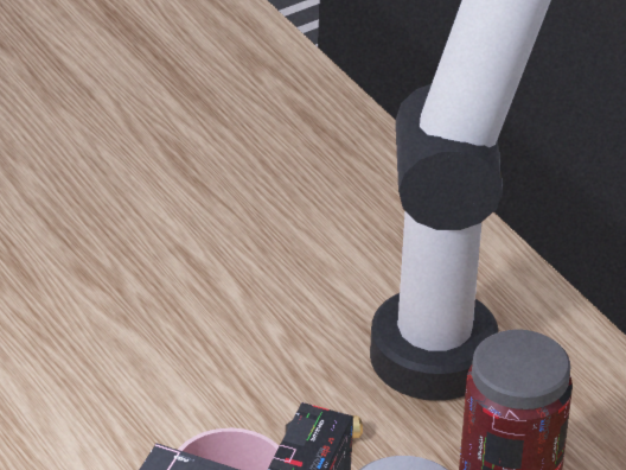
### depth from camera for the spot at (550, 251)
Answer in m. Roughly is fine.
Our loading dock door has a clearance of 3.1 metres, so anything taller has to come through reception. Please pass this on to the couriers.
About 2.5 metres

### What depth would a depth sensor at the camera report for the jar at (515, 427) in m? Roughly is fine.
About 1.8 metres

